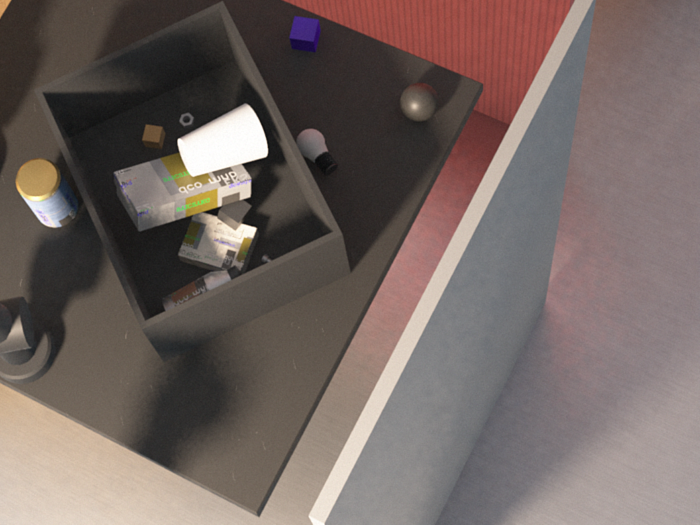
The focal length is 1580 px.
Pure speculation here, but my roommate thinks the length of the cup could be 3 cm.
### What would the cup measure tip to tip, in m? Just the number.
0.12

